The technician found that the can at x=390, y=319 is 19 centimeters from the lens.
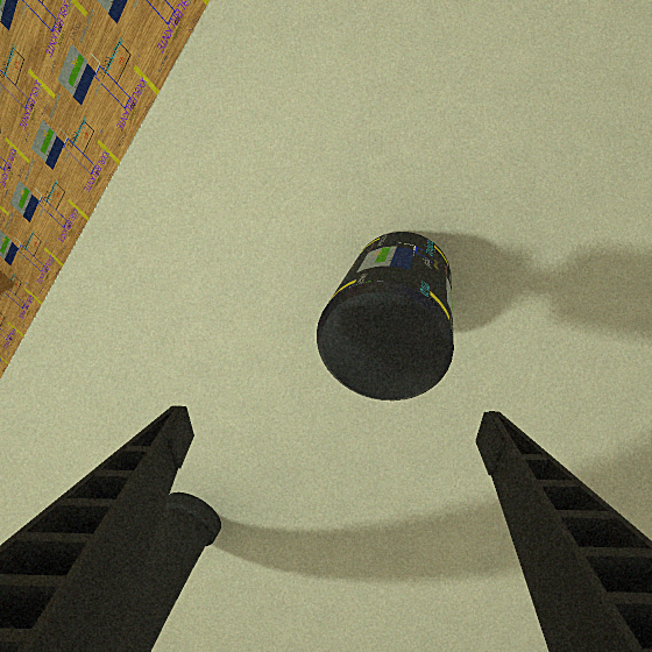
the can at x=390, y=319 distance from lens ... 19 centimeters
